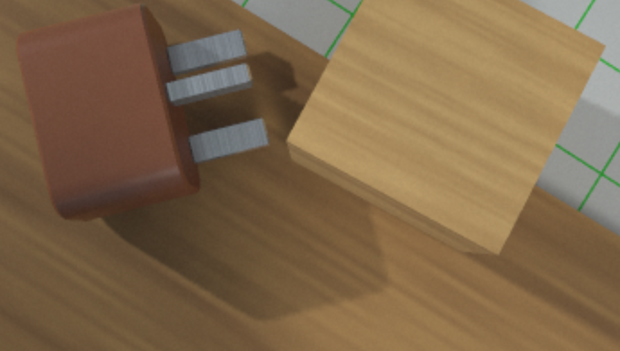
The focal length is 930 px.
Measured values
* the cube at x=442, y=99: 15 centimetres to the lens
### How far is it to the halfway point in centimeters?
7.5 centimetres

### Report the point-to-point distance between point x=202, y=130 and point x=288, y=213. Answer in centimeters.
2.4 centimetres

